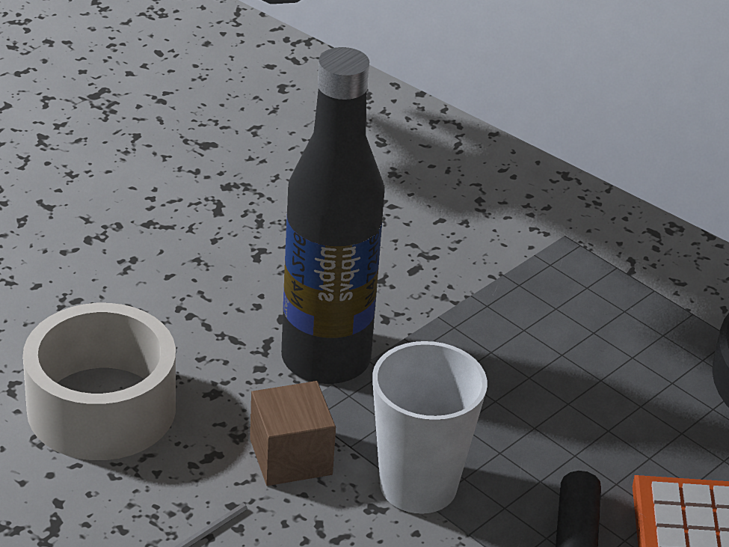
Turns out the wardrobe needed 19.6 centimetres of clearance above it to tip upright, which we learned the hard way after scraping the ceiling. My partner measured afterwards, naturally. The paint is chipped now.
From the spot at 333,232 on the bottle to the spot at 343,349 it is 9.8 centimetres.
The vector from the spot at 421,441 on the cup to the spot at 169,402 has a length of 17.6 centimetres.
